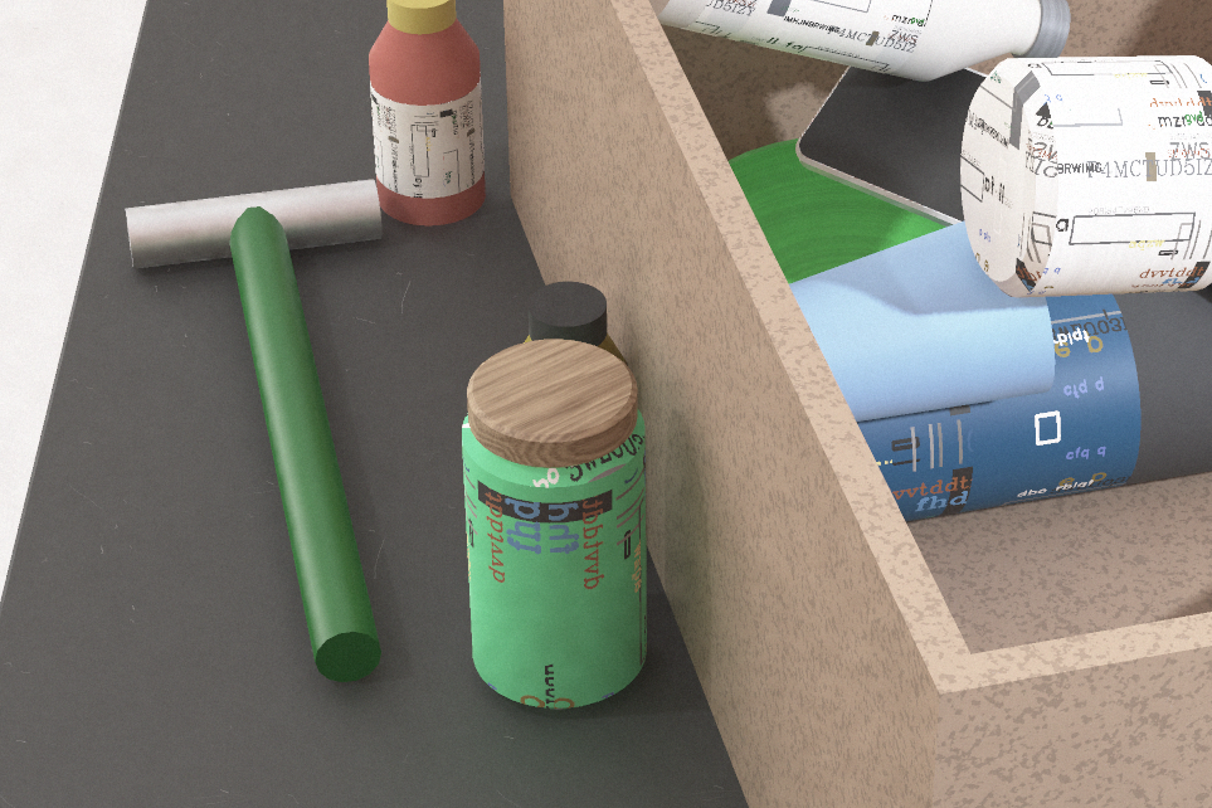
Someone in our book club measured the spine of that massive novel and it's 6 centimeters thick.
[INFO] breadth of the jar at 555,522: 6 centimeters
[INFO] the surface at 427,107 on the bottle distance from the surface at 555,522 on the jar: 34 centimeters
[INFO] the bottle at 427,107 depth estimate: 142 centimeters
